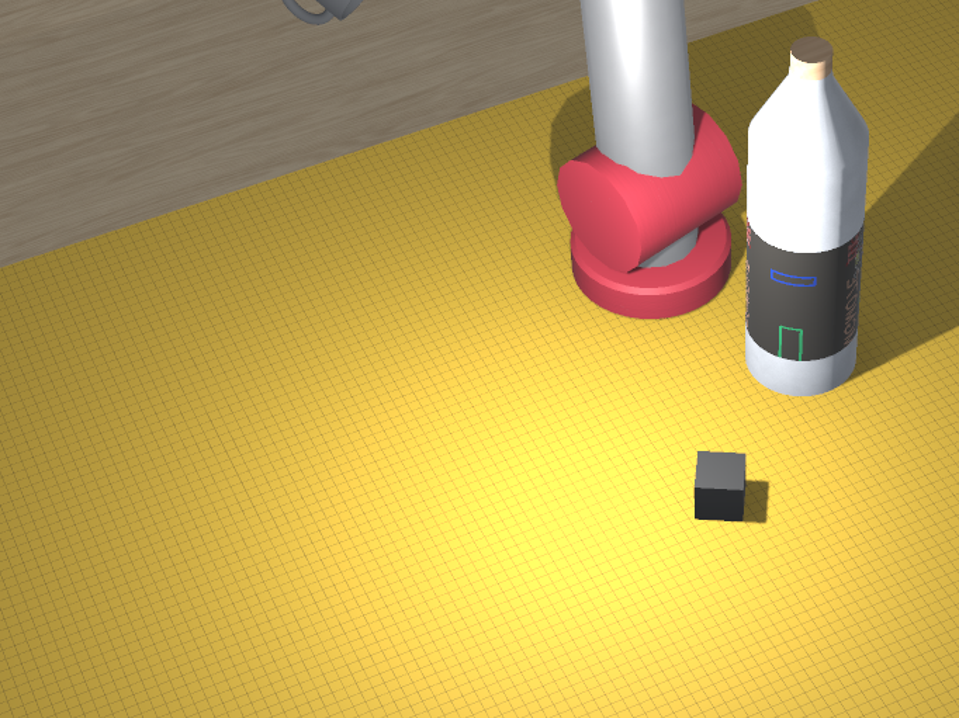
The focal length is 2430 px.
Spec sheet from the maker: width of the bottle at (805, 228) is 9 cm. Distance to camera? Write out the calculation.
Physical span ≈ 9.0 cm, as given
Edges: (746, 215), (863, 217)
Span in pixels = √((863 − 746)² + (217 − 215)²) = 117 px
Distance = focal length × physical span / span in pixels = 2430 × 9.0 / 117 = 186.9 cm
